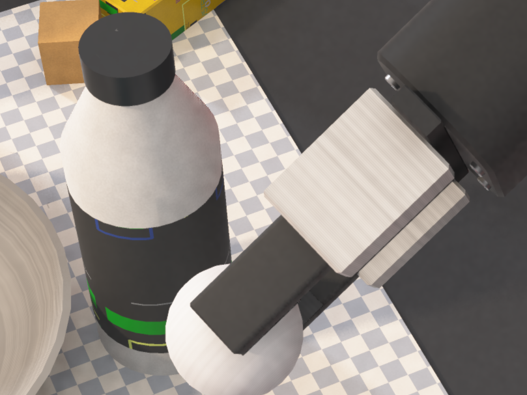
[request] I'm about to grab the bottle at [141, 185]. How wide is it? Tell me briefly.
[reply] The physical width of the bottle at [141, 185] comes out to 53 mm.
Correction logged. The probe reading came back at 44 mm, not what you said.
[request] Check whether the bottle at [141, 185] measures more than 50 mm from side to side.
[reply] no
